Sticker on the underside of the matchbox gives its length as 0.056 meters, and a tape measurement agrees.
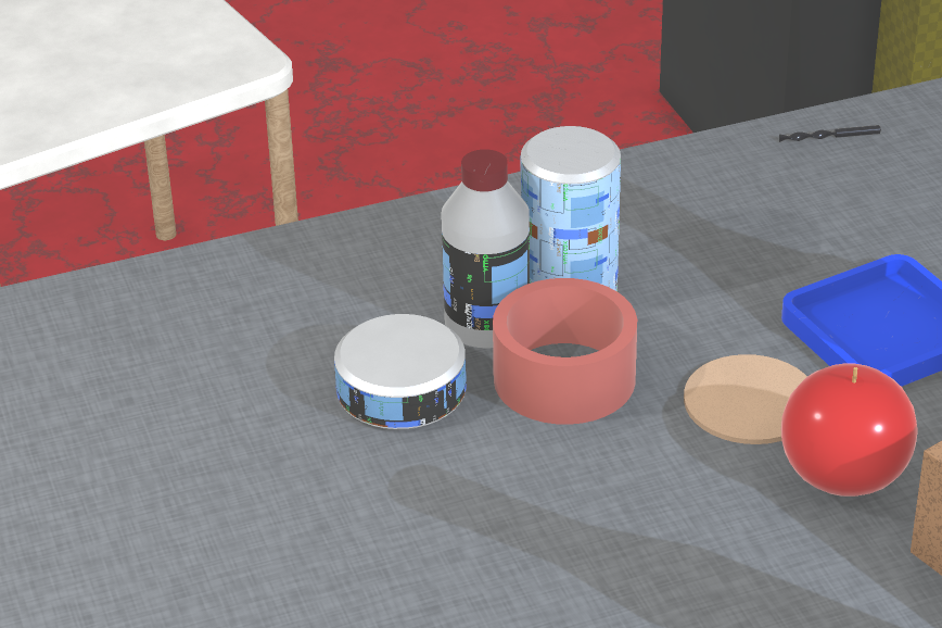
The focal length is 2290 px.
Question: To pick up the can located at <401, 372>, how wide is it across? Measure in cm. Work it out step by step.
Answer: Depth ≈ 147.2 cm
Edge pixels: (335, 371), (465, 371)
Apparent size = 465 − 335 = 130 px
Physical size = depth × apparent size / focal length = 147.2 × 130 / 2290 = 8.4 cm
